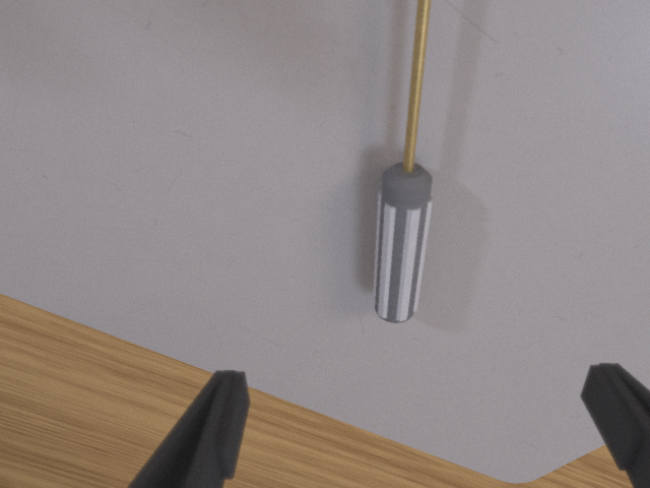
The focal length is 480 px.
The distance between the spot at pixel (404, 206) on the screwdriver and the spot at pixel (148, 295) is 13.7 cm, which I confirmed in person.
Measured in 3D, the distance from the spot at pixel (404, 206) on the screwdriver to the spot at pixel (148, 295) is 13.7 cm.
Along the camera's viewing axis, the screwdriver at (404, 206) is 15.5 cm out.
